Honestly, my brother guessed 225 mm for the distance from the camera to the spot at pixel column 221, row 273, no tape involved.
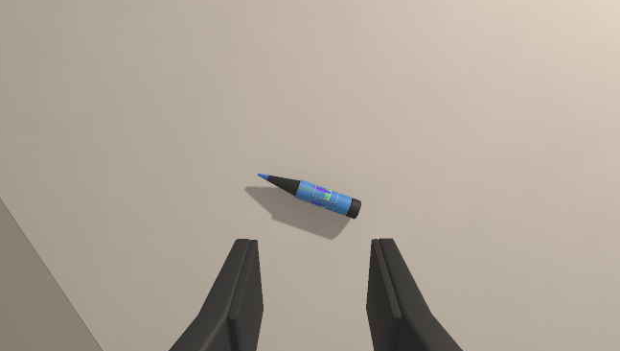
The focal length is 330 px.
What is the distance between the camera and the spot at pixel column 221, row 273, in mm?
71 mm
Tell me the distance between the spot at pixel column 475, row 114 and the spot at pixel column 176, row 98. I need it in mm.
291 mm
